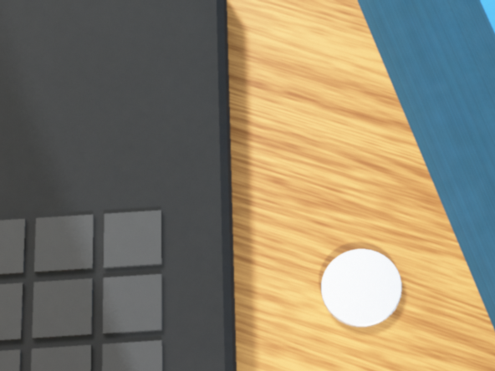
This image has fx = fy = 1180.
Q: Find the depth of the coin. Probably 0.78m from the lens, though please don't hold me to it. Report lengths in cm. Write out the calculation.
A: Actual span ≈ 2.3 cm
Edges: (321, 288), (400, 288)
Span in the image = 400 - 321 = 79 px
Depth = focal length * actual span / span in the image = 1180 * 2.3 / 79 = 34.4 cm
